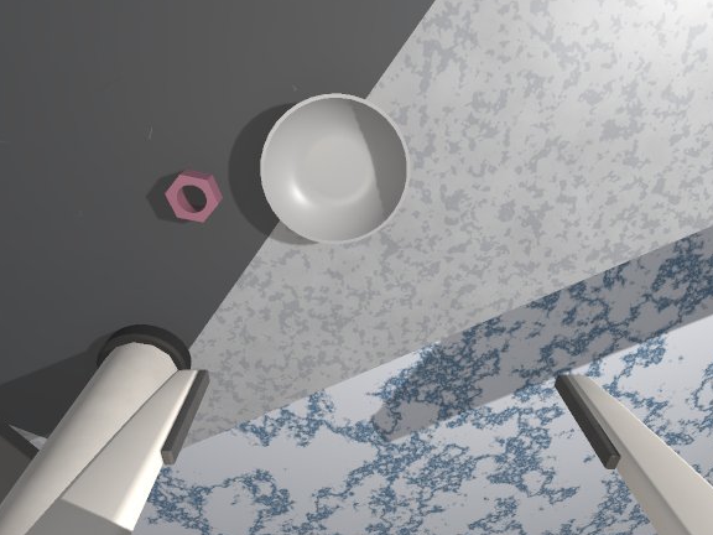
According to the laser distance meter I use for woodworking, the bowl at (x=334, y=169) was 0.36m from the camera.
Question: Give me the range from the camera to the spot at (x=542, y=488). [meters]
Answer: 1.706 meters

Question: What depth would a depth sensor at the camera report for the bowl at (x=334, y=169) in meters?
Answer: 0.36 meters

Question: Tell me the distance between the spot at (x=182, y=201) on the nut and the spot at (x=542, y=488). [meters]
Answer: 1.904 meters

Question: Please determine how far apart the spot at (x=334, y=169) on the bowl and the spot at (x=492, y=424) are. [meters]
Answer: 1.427 meters

